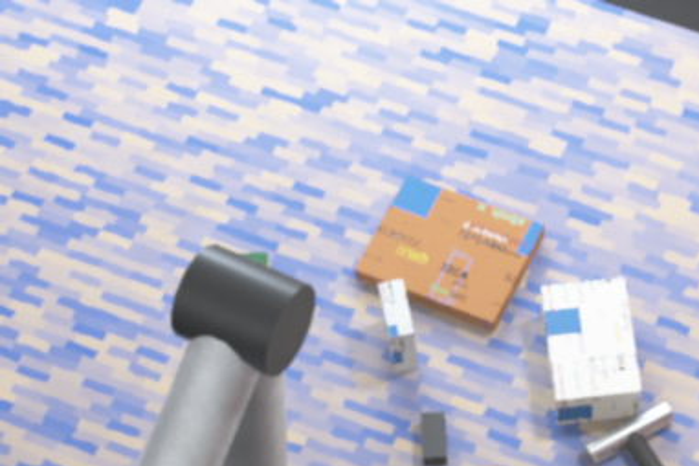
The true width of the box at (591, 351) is 0.1 m.
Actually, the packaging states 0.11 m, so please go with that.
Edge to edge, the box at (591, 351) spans 0.11 m.
